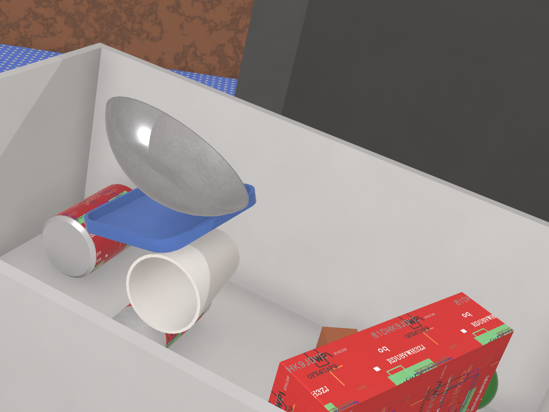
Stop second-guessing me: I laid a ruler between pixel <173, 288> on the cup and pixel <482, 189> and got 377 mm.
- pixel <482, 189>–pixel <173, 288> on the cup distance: 377 mm
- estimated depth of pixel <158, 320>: 745 mm
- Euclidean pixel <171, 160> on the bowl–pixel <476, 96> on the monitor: 344 mm
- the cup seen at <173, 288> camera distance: 781 mm
